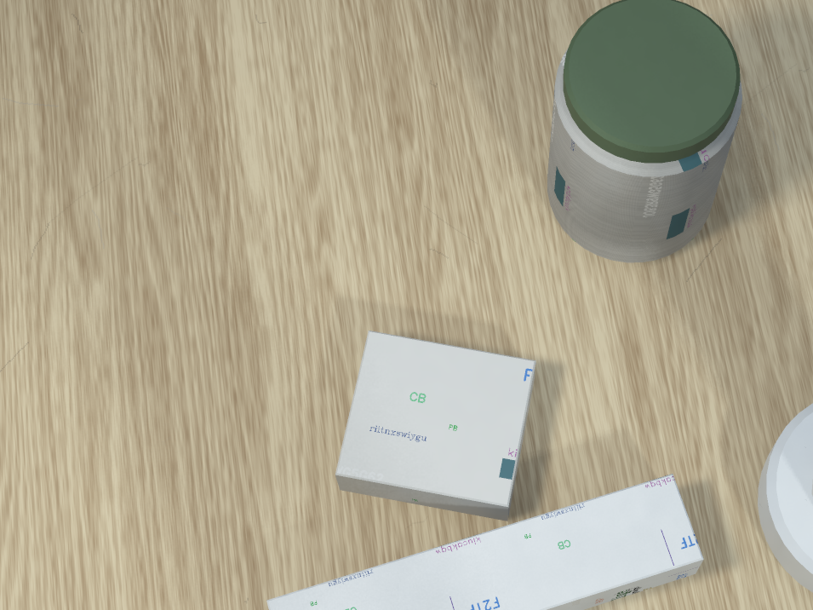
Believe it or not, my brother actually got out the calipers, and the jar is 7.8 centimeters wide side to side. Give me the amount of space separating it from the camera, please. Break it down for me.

Actual size ≈ 7.8 cm (your figure)
Endpoints: (553, 102), (727, 155)
Apparent size = sqrt((727 - 553)^2 + (155 - 102)^2) = 182 px
Focal length ≈ 1700 px
Depth = focal length * actual size / apparent size = 1700 * 7.8 / 182 = 72.9 cm
